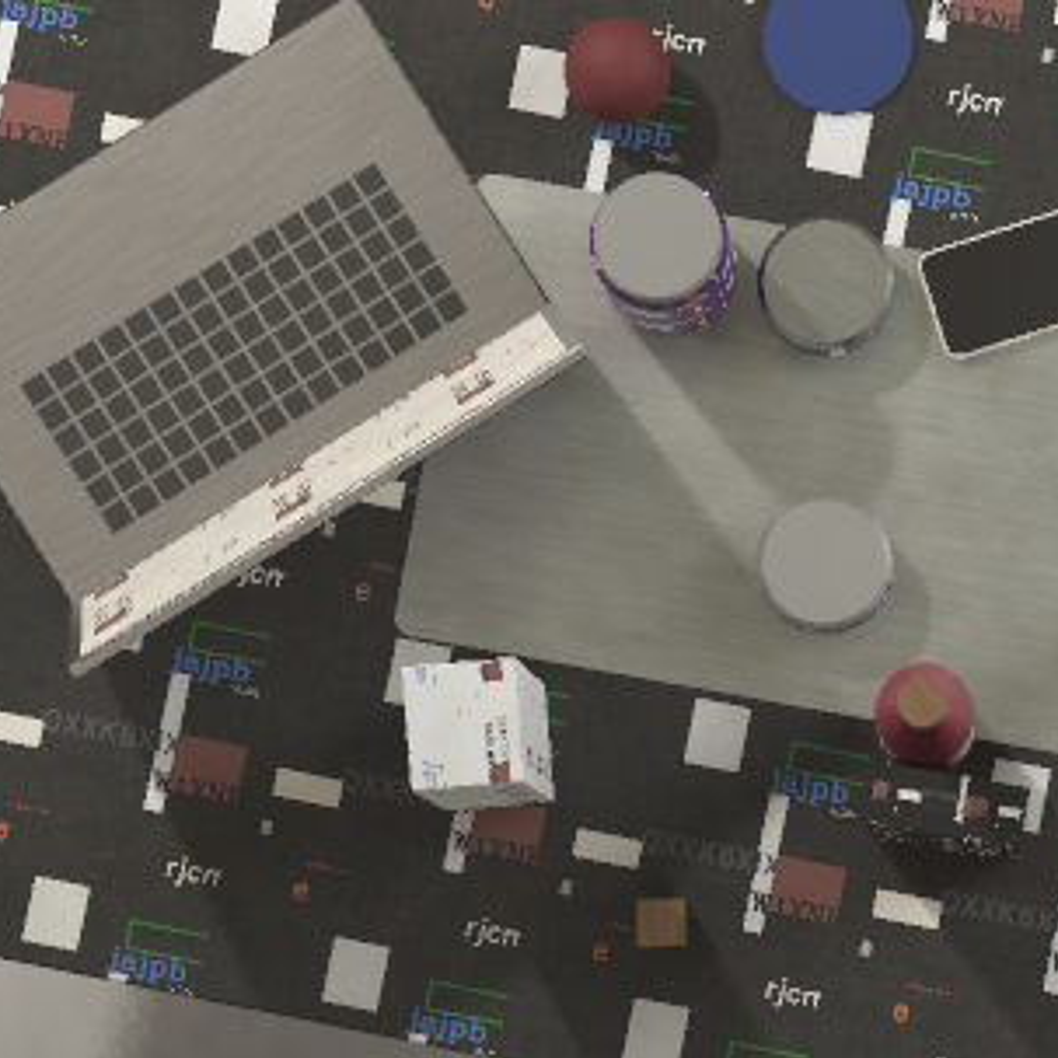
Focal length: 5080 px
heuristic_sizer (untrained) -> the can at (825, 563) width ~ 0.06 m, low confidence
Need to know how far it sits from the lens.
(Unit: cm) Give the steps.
Real size ≈ 8.1 cm
Endpoints: (767, 593), (883, 535)
Size in the image = √((883 − 767)² + (593 − 535)²) = 130 px
Distance from the camera = focal length × real size / size in the image = 5080 × 8.1 / 130 = 316.5 cm
